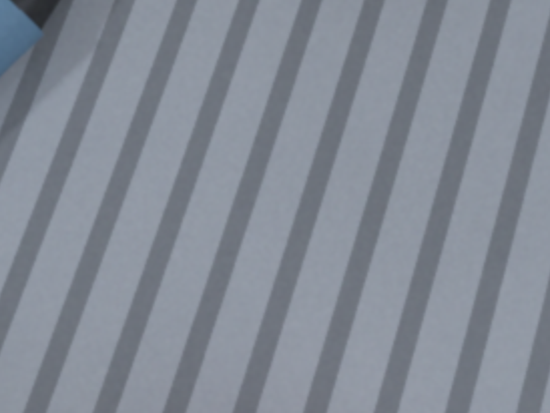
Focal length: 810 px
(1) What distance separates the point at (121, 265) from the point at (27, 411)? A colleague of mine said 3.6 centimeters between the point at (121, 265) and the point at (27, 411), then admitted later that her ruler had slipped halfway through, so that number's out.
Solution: Approximately 3.4 centimeters.
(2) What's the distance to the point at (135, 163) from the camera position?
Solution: Approximately 17.7 centimeters.
